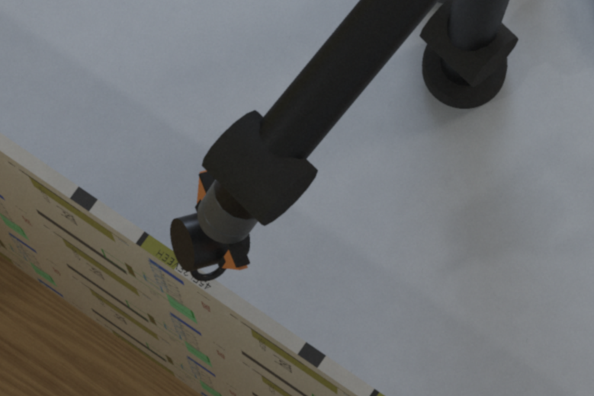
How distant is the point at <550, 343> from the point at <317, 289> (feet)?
1.1

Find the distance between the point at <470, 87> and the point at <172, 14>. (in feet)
1.5

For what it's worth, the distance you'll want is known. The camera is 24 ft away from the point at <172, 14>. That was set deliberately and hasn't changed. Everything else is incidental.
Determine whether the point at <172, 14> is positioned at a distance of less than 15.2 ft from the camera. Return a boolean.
False

